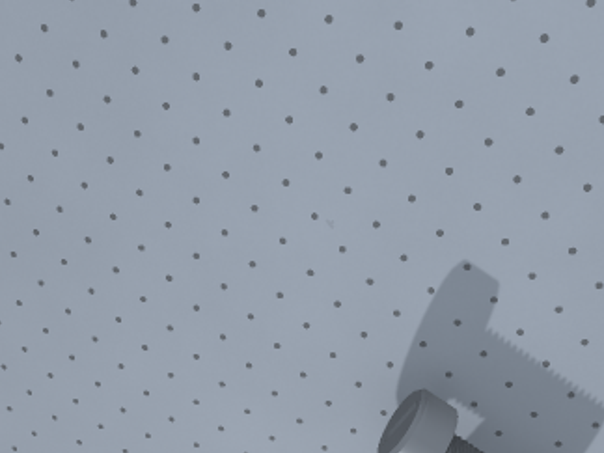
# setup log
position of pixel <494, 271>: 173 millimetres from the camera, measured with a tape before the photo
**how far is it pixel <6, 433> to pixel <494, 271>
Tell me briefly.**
I get 166 millimetres.

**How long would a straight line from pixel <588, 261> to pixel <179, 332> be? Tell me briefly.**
It comes to 112 millimetres.

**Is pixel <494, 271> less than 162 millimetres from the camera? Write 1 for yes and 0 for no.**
0

